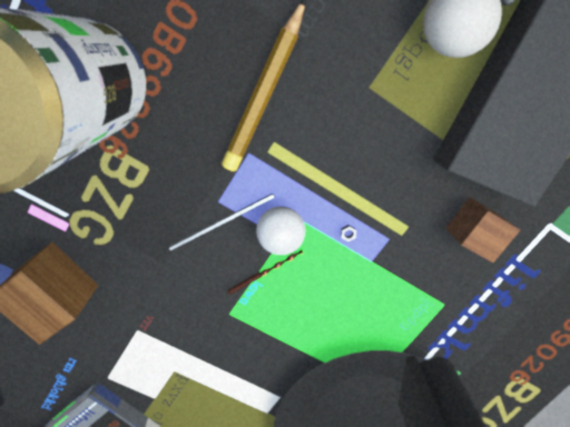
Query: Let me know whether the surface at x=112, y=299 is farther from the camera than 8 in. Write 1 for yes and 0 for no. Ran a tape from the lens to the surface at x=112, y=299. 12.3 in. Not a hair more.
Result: 1
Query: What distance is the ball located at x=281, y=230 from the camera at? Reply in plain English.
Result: The range from the camera to the ball located at x=281, y=230 is 10.4 in.
